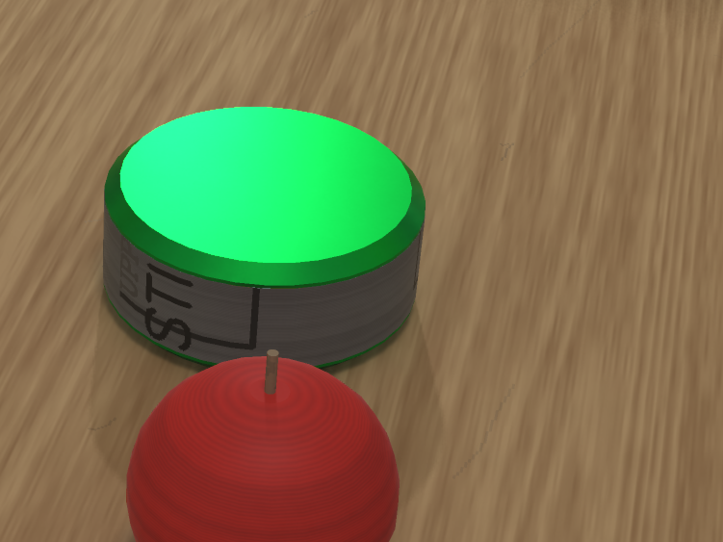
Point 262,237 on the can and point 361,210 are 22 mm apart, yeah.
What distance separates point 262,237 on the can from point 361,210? 22 mm
